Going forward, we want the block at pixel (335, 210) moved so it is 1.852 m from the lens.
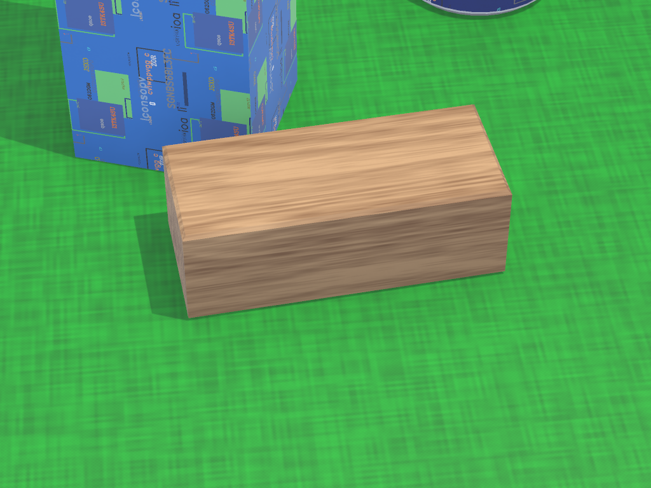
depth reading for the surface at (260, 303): 0.669 m
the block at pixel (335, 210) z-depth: 0.649 m
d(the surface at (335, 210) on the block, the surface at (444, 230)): 0.043 m
